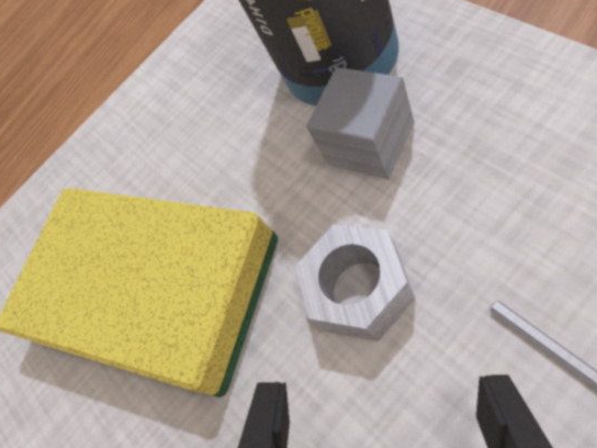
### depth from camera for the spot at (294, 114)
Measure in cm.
25.9 cm

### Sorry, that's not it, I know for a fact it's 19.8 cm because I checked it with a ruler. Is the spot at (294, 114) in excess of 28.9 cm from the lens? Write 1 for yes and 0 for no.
0

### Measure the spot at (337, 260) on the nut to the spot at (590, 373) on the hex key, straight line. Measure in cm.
7.4 cm

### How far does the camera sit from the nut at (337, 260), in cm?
15.5 cm

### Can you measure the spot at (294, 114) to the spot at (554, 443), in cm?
14 cm

